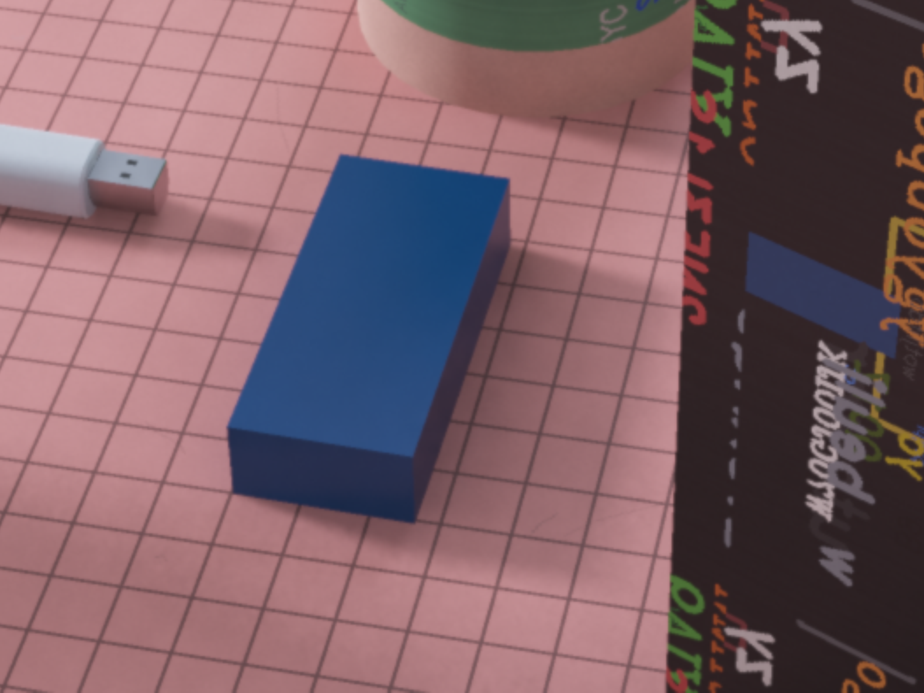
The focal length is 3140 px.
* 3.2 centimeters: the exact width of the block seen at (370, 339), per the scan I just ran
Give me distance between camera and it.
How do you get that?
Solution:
True size: about 3.2 cm (from the question)
Endpoints: (277, 303), (467, 368)
Apparent size = sqrt((467 - 277)^2 + (368 - 303)^2) = 201 px
Distance = focal length * true size / apparent size = 3140 * 3.2 / 201 = 50.0 cm
